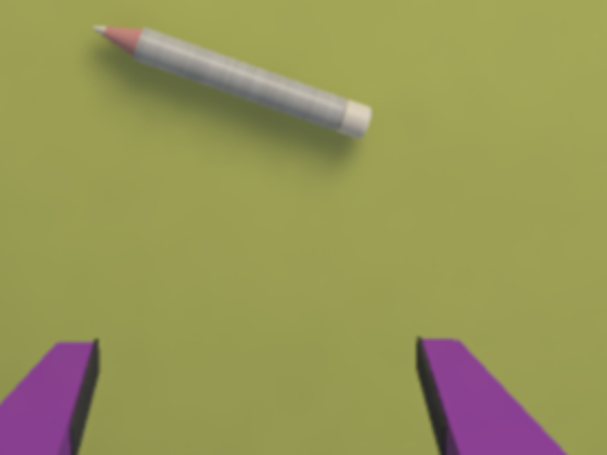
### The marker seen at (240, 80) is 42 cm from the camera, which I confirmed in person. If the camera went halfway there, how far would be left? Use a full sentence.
That would be 21 cm.

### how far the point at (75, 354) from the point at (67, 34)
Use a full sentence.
A string stretched from the point at (75, 354) to the point at (67, 34) would measure 28.6 cm.

